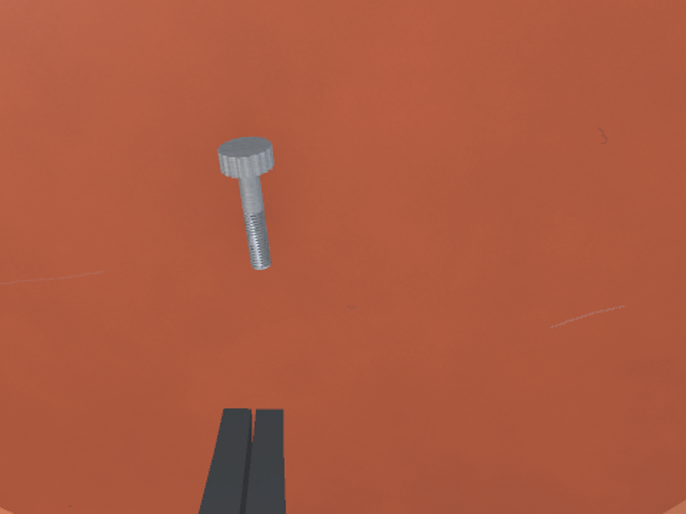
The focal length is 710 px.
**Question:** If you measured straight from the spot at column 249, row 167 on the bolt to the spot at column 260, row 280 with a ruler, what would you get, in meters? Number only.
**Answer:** 0.046

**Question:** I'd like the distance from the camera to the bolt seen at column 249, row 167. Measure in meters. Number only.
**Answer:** 0.18

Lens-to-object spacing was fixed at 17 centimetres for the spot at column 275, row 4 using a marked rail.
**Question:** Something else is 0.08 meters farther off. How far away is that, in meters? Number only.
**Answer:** 0.25

